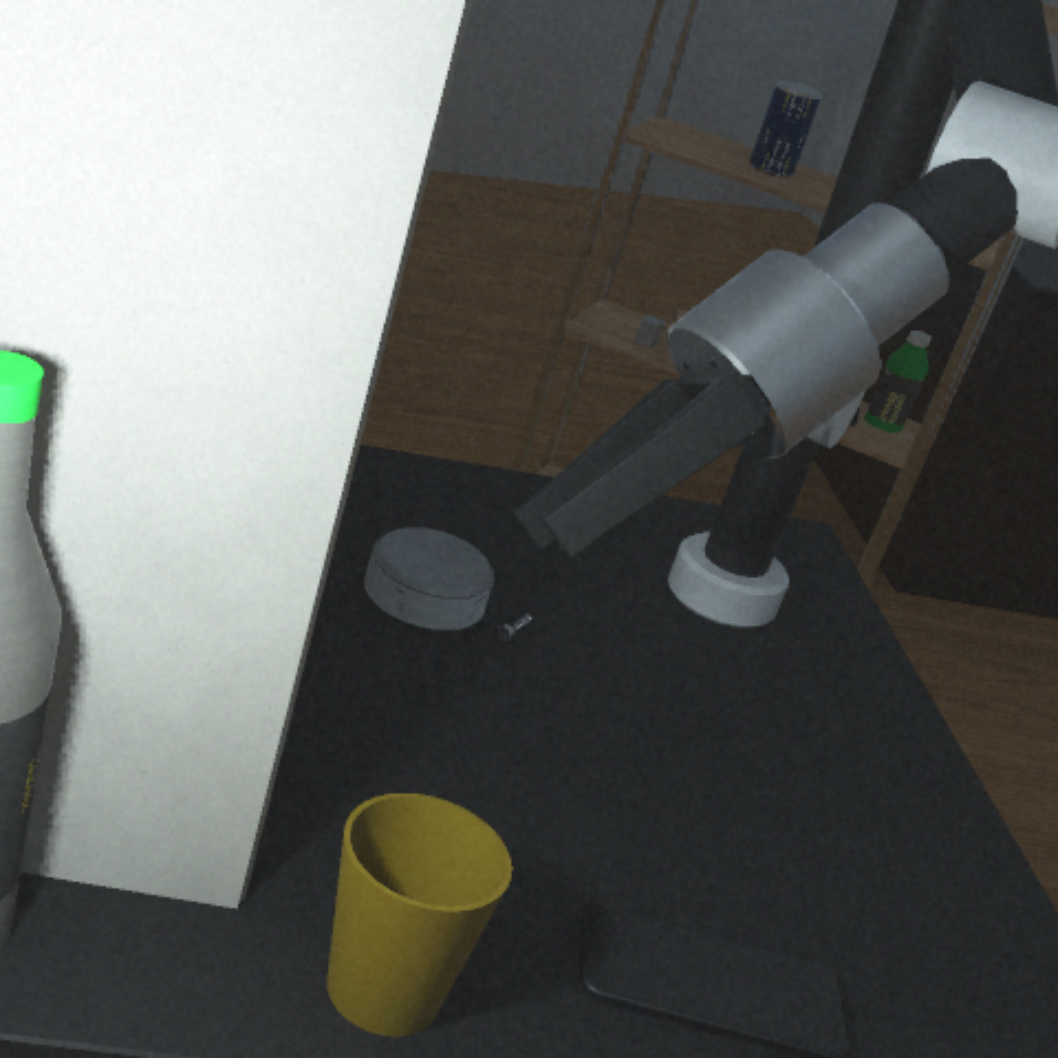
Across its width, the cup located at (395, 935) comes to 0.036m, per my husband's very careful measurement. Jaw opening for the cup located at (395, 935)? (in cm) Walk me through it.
Actual size = 3.6 cm (your figure)
So the width is 3.6 cm.
